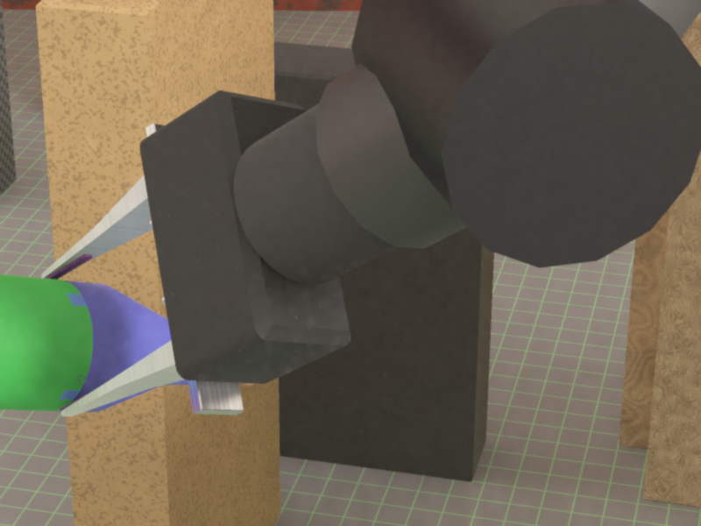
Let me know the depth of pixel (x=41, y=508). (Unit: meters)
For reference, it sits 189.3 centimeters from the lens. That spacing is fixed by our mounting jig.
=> 1.893 meters
